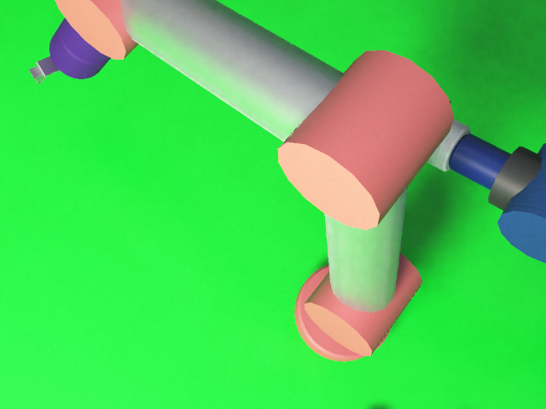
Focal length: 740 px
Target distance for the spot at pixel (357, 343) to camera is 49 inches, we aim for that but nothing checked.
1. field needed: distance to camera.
36.2 inches.
